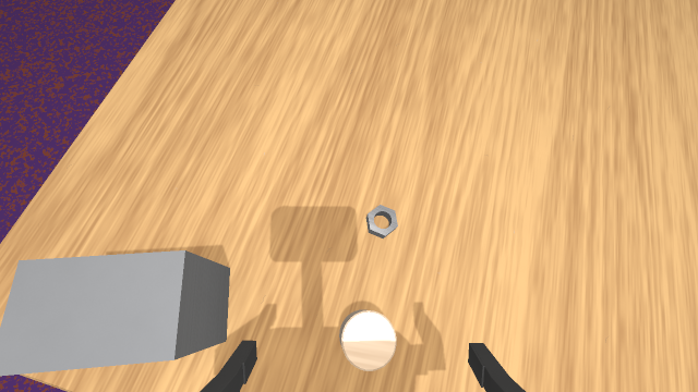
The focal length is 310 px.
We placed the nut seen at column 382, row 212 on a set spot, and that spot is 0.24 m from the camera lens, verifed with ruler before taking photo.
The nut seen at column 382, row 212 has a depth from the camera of 0.24 m.
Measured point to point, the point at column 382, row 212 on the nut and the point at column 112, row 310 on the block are 0.171 m apart.
